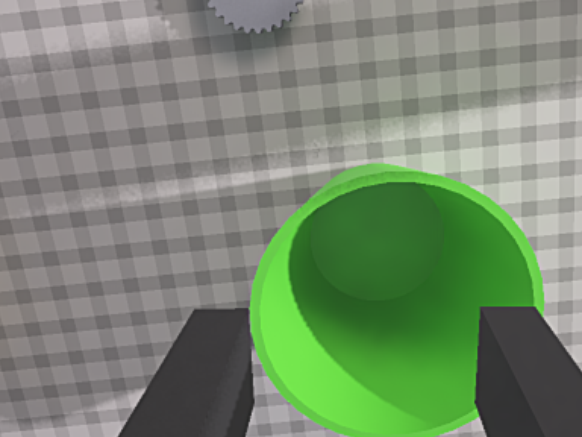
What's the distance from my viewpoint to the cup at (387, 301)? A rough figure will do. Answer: 27 centimeters.
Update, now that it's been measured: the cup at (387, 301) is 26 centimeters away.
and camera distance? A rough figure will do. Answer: 26 centimeters.
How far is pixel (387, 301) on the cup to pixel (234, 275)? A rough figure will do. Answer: 6 centimeters.
